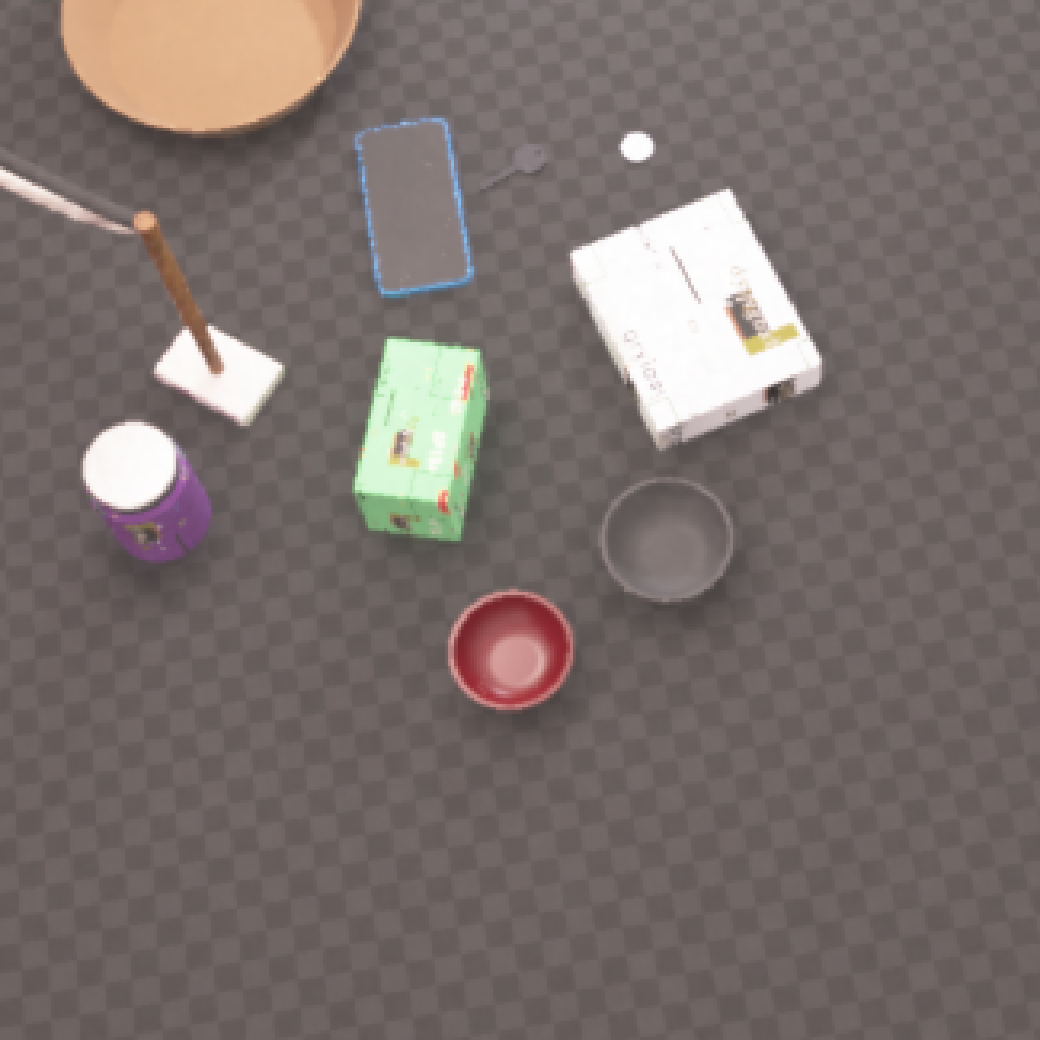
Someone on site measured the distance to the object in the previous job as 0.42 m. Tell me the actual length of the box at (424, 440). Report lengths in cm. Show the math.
Distance from the camera ≈ 146.8 cm
Endpoints: (403, 531), (441, 347)
Apparent size = √((441 - 403)² + (531 - 347)²) = 188 px
Focal length ≈ 2030 px
True size = distance from the camera · apparent size / focal length = 146.8 · 188 / 2030 = 13.6 cm
